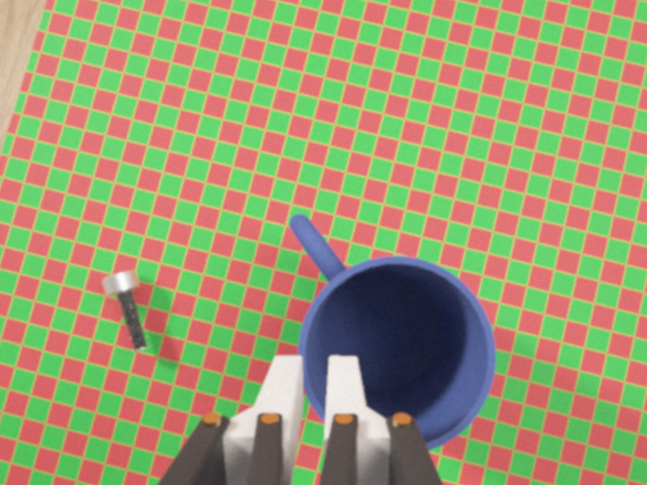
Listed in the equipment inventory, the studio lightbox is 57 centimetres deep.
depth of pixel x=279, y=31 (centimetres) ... 32
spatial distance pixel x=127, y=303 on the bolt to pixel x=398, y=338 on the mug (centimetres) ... 16
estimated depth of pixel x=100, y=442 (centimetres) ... 30
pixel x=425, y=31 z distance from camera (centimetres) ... 31
